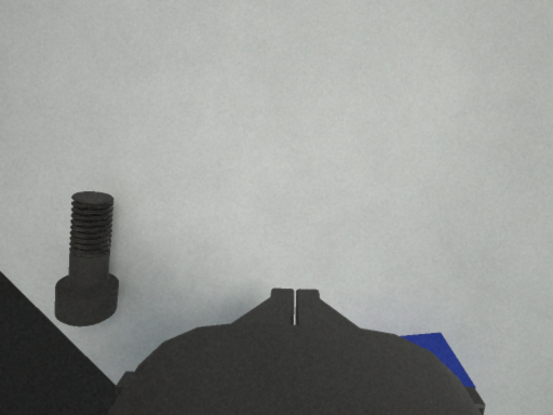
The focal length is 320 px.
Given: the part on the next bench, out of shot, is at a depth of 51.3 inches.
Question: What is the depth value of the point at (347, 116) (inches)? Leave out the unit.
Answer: 6.3

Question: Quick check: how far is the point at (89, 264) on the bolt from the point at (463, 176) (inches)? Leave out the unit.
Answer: 7.8

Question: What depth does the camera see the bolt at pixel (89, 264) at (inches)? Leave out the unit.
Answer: 6.6

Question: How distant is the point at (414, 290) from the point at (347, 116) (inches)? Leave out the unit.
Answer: 4

